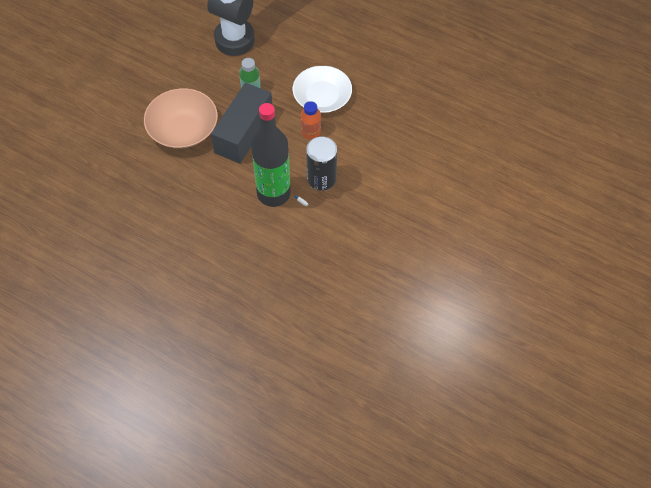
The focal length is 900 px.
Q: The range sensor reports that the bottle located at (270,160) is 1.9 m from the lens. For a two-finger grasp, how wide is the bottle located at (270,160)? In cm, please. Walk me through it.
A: Depth ≈ 190.0 cm (as stated)
Opposite edges: (252, 156), (288, 153)
Apparent size = √((288 - 252)² + (156 - 153)²) = 36 px
Real size = depth · apparent size / focal length = 190.0 · 36 / 900 = 7.6 cm
